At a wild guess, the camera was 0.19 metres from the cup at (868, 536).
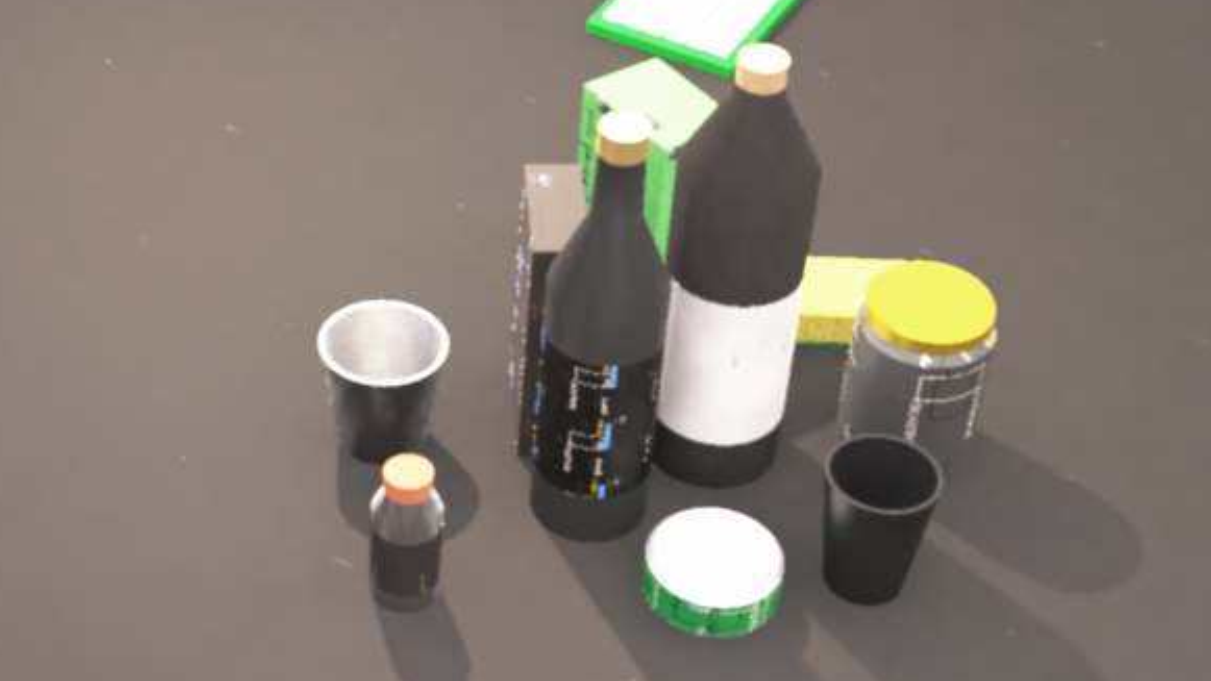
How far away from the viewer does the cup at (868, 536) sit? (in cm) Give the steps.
Real size ≈ 6.2 cm
Edge pixels: (824, 519), (928, 519)
Size in pixels = 928 − 824 = 104 px
Focal length ≈ 2440 px
Distance from the camera = focal length × real size / size in pixels = 2440 × 6.2 / 104 = 145.5 cm
